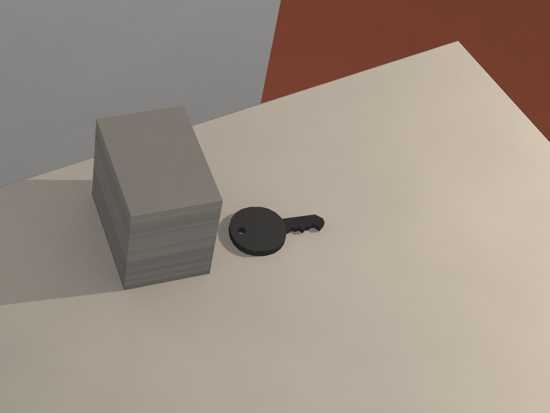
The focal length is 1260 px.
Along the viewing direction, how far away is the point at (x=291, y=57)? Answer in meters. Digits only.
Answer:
1.922
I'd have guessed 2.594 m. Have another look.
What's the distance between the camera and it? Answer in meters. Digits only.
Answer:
1.922
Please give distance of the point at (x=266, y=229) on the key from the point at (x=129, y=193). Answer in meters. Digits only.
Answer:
0.082
